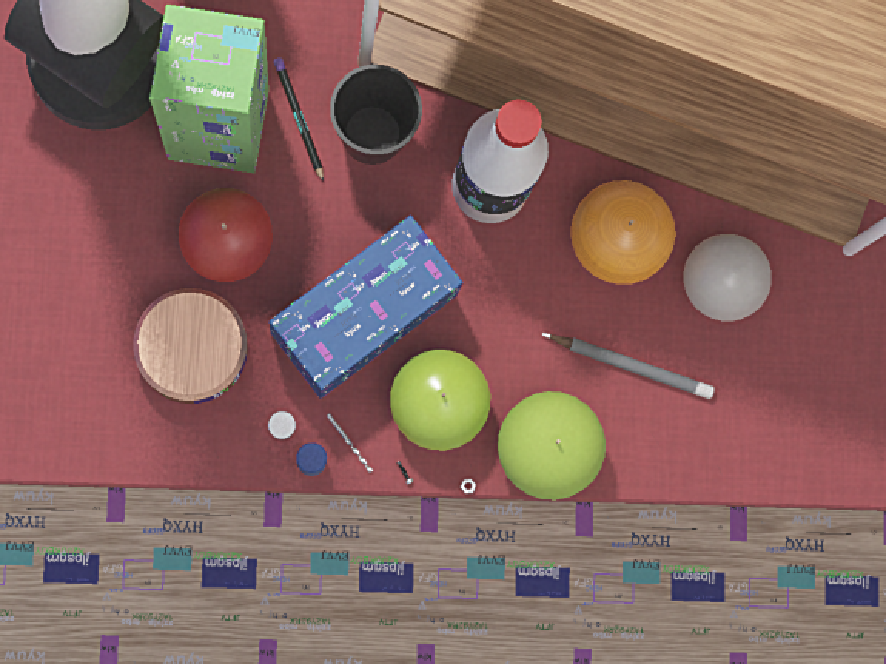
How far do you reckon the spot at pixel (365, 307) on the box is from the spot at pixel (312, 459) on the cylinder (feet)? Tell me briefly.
About 0.4 feet.

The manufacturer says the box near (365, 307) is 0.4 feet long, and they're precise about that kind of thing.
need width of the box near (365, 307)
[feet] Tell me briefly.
0.2 feet wide.

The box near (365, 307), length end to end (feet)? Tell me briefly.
It's 0.4 feet long.

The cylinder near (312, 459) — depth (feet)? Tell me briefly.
That's 4.9 feet.

